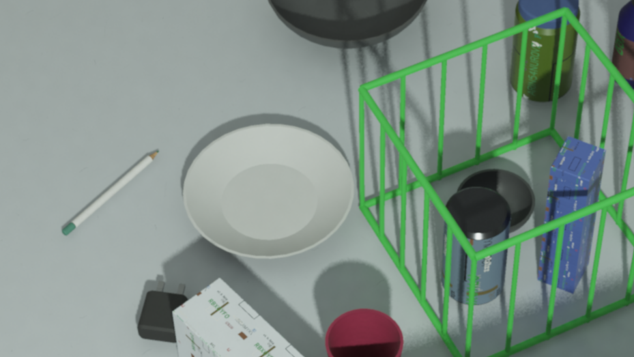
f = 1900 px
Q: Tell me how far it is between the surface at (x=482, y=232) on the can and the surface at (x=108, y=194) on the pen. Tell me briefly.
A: Somewhere around 0.43 metres.
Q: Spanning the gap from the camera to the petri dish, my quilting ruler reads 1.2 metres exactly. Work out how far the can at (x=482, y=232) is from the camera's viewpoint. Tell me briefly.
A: Estimated at 1.88 metres.
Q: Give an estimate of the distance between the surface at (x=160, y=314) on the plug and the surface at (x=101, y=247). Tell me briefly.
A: Looks like 0.13 metres.
